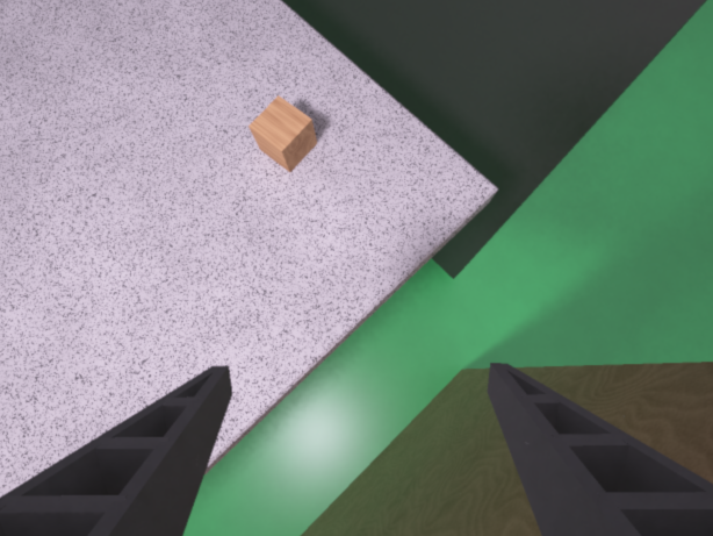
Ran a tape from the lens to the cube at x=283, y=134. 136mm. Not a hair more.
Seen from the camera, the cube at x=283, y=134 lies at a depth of 136mm.
